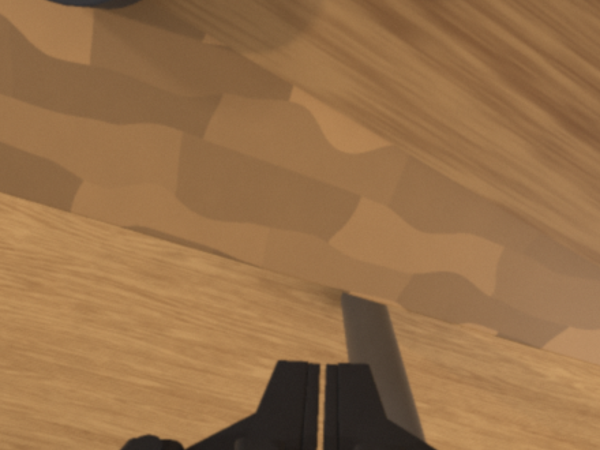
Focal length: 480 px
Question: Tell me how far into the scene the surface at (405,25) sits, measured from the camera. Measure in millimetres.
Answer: Looks like 196 mm.

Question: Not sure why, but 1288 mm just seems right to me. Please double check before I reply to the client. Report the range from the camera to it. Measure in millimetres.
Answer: The surface at (405,25) sits about 196 mm away.

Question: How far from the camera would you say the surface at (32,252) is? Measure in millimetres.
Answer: The camera is 949 mm from the surface at (32,252).

